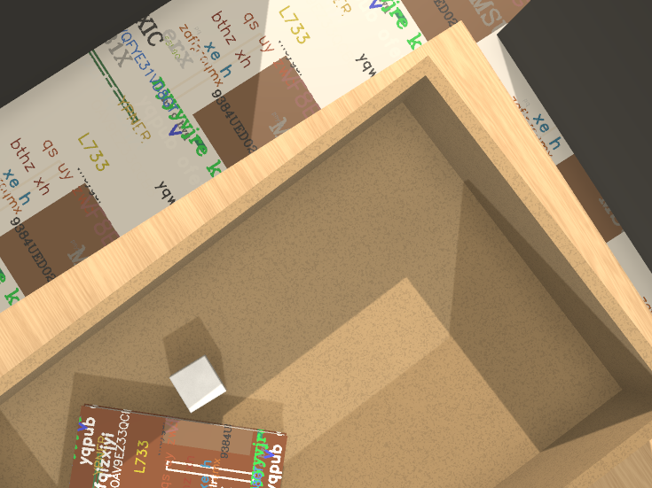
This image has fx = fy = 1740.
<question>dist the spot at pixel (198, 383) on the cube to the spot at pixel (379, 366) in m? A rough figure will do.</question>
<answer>About 0.2 m, straight-line.</answer>
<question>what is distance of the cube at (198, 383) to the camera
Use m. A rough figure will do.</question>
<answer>That's 1.7 m.</answer>
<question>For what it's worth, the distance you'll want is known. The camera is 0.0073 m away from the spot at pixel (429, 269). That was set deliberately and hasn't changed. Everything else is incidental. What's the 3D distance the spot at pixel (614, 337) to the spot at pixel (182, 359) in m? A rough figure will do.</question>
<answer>It comes to 0.4 m.</answer>
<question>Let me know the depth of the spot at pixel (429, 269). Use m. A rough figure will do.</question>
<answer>About 1.8 m, going by the photo. Is 0.0073 m a typo?</answer>
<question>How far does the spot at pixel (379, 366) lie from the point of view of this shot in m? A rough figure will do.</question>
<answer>The depth is 1.8 m.</answer>
